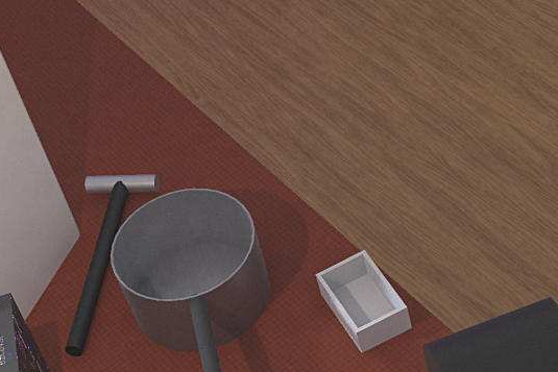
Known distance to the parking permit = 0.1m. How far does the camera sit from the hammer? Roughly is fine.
approximately 2.4m
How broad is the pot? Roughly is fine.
approximately 0.2m
